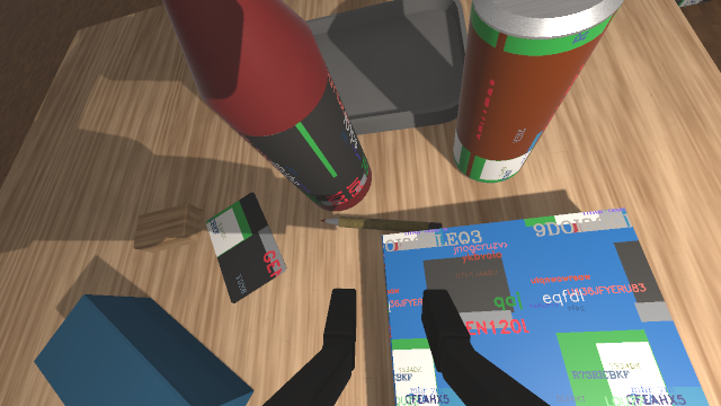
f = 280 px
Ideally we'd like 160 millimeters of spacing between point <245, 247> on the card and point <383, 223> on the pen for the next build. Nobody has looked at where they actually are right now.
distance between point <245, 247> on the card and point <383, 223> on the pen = 125 millimeters.
